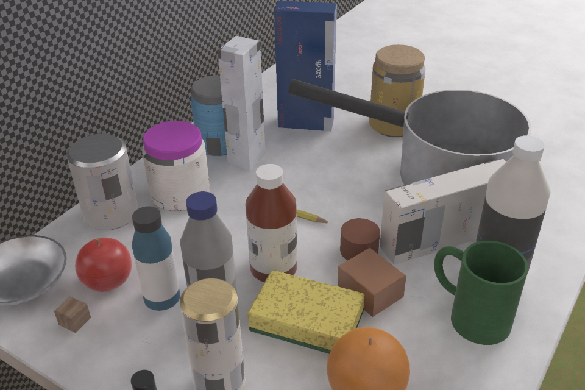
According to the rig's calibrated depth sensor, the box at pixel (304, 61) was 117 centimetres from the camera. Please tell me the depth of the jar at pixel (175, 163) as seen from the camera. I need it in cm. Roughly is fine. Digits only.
101
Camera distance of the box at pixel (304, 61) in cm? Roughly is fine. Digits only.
117
